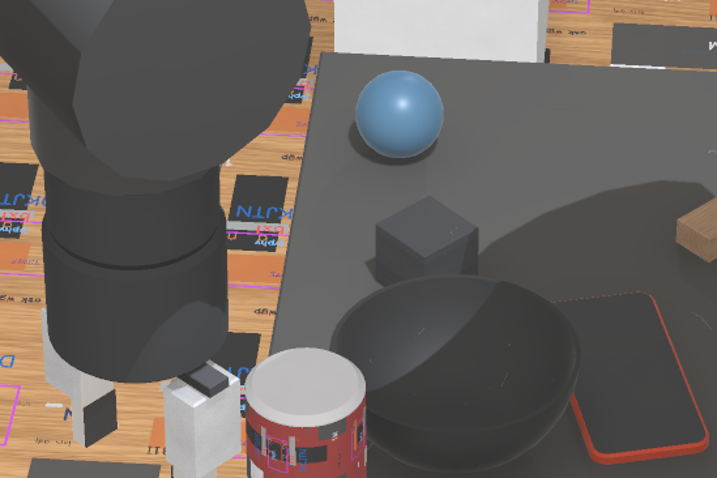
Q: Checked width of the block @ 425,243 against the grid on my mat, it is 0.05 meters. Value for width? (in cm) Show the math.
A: Physical size ≈ 5.0 cm (as stated)
So the width is 5.0 cm.
